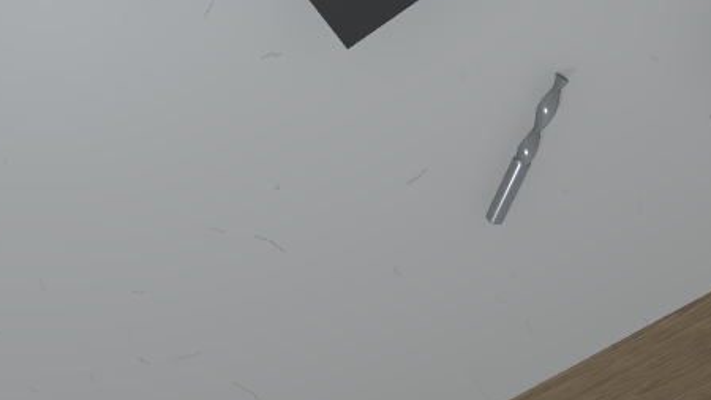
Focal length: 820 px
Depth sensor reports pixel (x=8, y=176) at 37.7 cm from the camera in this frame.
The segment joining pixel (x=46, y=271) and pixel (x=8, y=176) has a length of 5.7 cm.
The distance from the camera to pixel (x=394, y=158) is 38 cm.
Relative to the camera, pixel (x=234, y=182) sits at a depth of 38.3 cm.
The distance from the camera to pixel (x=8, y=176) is 37.7 cm.
